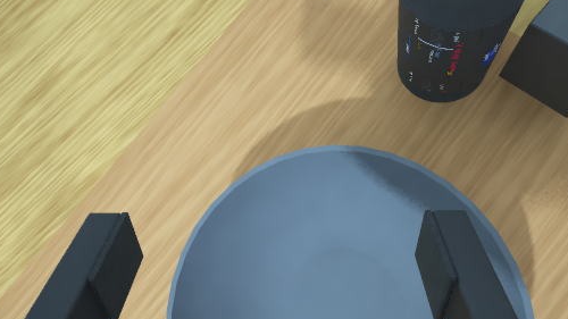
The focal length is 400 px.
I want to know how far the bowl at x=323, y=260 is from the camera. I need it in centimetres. Around 23.4 centimeters.
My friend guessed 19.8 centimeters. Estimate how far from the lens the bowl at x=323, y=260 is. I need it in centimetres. Around 23.4 centimeters.
